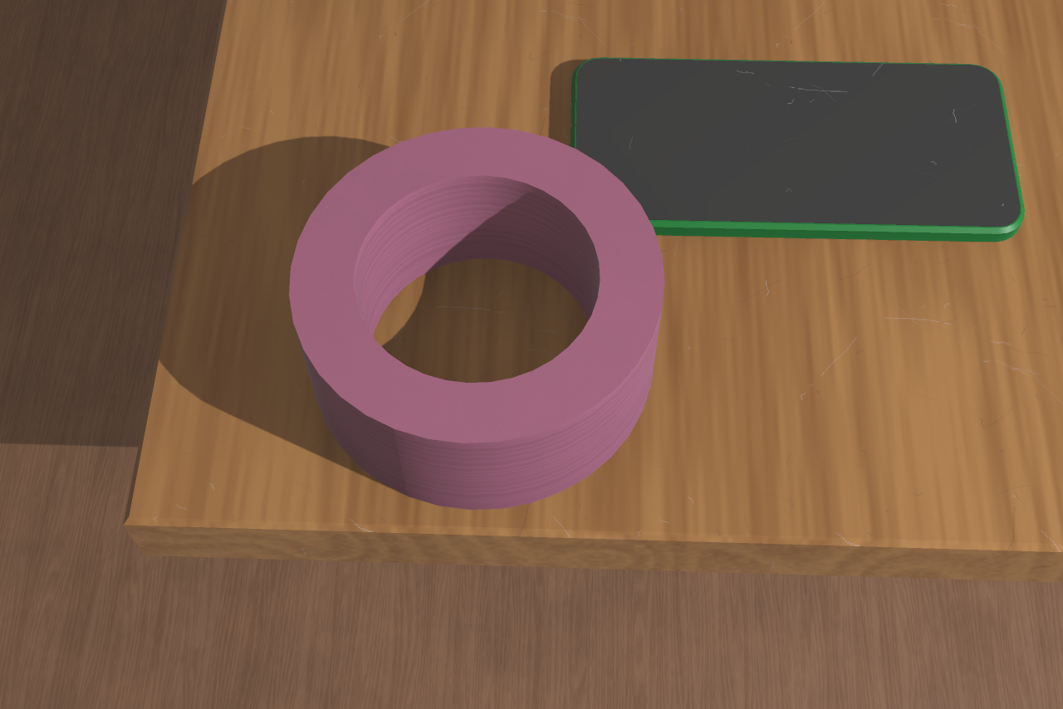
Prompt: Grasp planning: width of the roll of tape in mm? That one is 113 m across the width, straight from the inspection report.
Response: That 113 m doesn't fit this picture. I'd estimate 113 mm.

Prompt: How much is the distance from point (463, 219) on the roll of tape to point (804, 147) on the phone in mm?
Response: Around 129 mm.

